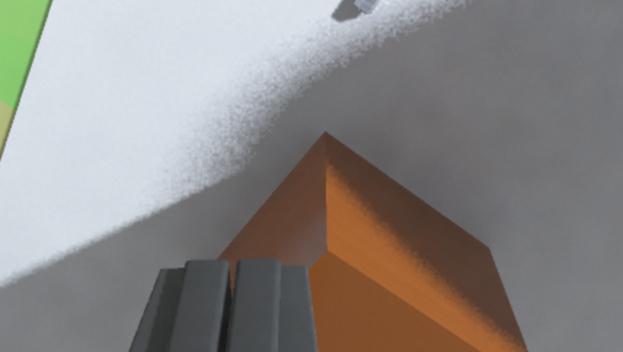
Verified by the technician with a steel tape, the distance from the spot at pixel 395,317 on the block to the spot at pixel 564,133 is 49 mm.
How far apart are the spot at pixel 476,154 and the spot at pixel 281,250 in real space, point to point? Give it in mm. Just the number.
40

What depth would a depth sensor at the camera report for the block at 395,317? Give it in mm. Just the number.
100

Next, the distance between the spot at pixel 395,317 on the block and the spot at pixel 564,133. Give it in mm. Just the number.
49

